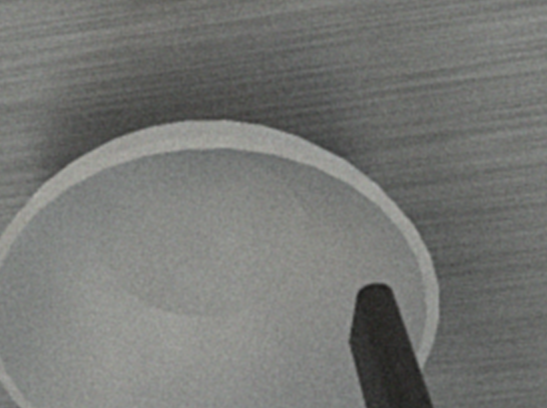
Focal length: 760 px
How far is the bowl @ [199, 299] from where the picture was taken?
About 238mm

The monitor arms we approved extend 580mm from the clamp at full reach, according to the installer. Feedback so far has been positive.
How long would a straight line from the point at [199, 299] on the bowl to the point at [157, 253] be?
About 22mm

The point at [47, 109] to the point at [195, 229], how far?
About 55mm

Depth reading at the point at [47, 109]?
About 199mm

